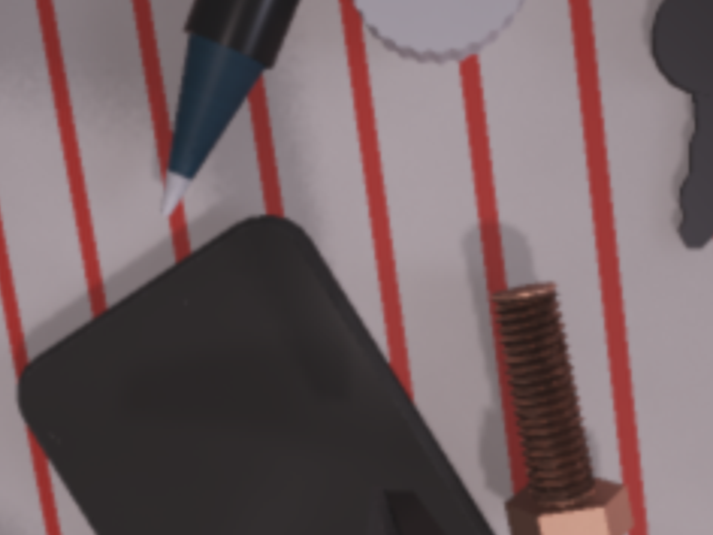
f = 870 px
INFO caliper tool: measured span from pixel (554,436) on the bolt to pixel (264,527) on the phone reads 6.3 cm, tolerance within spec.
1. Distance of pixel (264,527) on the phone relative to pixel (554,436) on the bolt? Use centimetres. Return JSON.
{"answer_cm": 6.3}
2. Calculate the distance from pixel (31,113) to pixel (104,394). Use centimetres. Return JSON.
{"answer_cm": 6.5}
